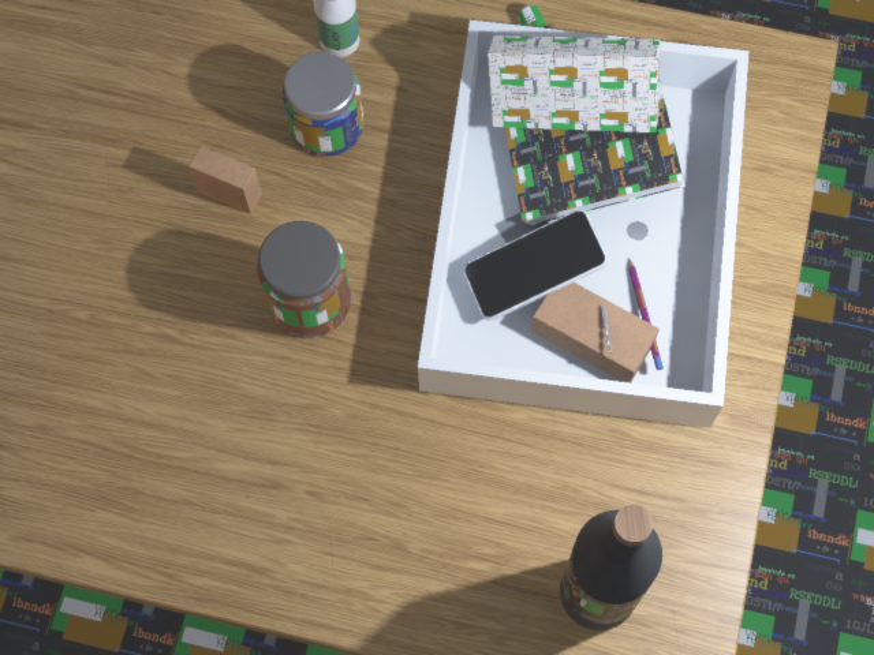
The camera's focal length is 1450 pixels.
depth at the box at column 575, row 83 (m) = 1.49
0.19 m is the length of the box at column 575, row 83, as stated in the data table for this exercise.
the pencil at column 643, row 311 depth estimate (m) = 1.65
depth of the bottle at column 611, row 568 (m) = 1.33
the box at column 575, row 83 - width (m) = 0.1
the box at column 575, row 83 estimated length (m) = 0.19
